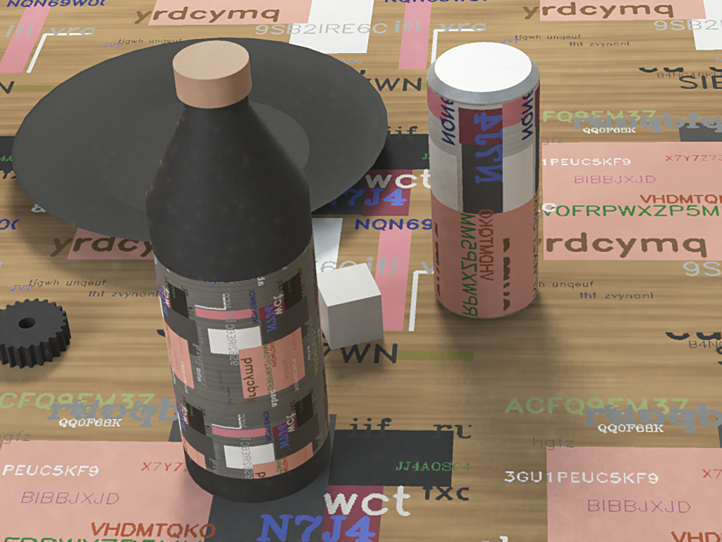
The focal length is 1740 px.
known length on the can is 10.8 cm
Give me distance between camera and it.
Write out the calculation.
Physical size: about 10.8 cm (given)
Edge pixels: (483, 42), (483, 320)
Size in pixels = 320 - 42 = 278 px
Depth = focal length * physical size / size in pixels = 1740 * 10.8 / 278 = 67.6 cm
